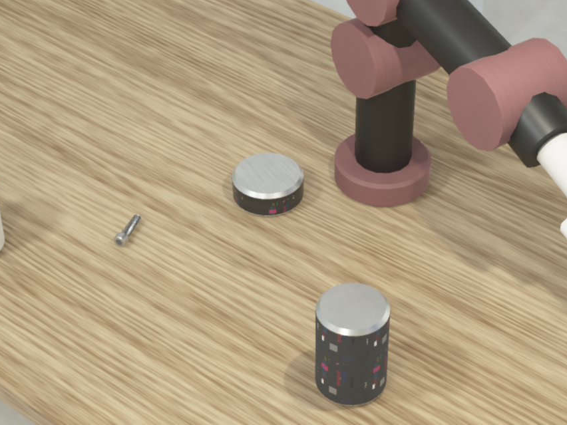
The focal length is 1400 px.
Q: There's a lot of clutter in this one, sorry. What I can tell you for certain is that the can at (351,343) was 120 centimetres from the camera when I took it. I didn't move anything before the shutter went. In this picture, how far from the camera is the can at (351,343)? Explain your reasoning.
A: Depth = 120.0 cm (from the question)
There's nothing to calculate: the depth is 120.0 cm.
